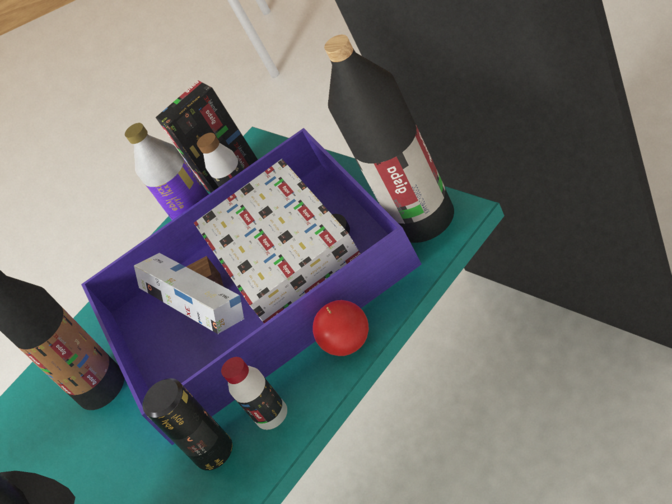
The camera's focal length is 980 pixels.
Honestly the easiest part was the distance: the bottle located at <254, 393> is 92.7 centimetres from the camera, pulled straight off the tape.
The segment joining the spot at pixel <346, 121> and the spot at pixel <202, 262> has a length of 27.9 centimetres.
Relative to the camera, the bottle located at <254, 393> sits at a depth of 92.7 centimetres.
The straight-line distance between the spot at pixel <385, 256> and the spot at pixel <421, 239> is 6.6 centimetres.
